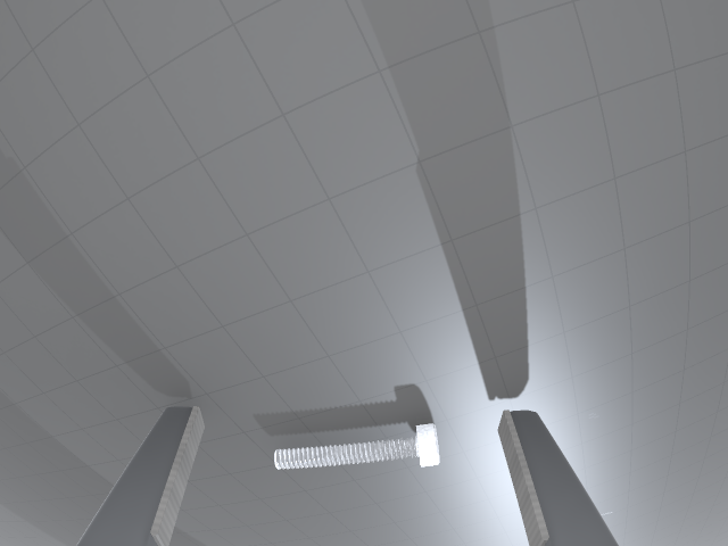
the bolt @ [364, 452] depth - 10 cm
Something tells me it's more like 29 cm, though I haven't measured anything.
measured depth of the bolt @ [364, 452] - 10 cm
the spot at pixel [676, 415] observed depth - 11 cm
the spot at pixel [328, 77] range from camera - 6 cm
